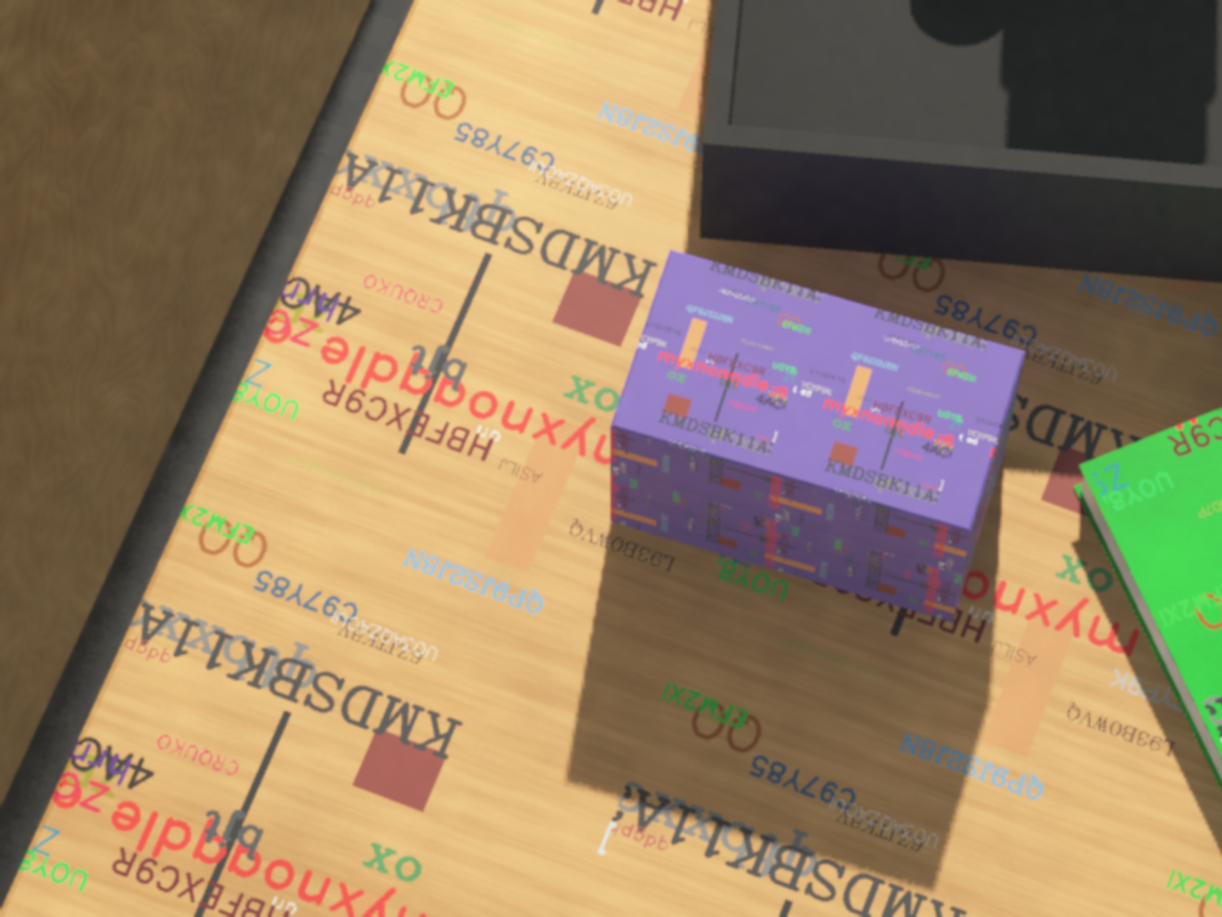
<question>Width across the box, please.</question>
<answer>~0.12m</answer>
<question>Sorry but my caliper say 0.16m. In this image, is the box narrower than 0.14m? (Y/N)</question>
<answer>N</answer>
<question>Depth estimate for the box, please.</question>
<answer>~1.98m</answer>
